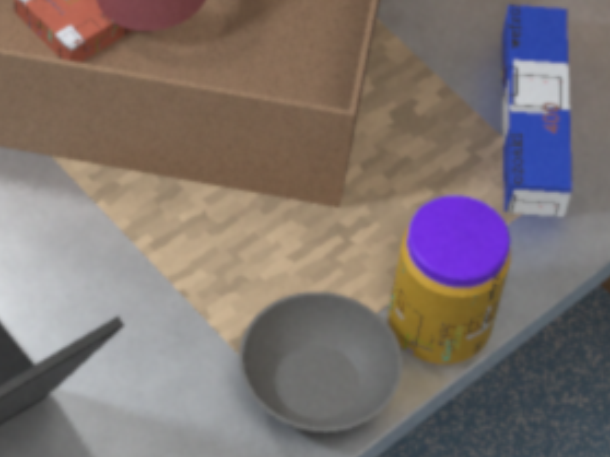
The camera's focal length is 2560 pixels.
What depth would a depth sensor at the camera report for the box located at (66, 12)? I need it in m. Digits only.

2.08

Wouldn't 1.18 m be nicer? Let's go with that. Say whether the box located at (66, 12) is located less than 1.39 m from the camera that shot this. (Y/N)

N

